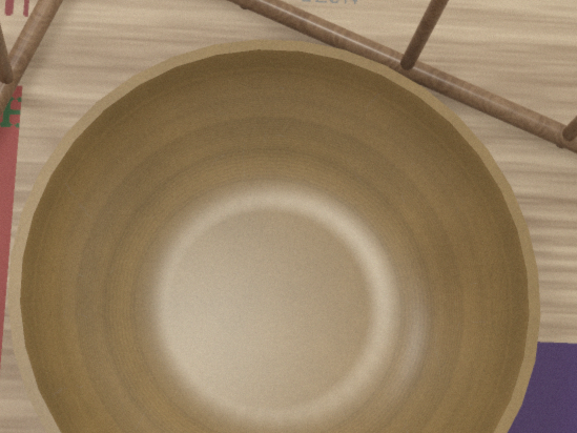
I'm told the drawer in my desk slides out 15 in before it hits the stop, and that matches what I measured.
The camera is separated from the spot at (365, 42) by 14.9 in.
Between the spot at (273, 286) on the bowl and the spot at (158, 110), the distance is 2.3 in.
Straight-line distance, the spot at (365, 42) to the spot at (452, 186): 2.1 in.
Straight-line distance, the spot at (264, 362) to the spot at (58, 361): 2.2 in.
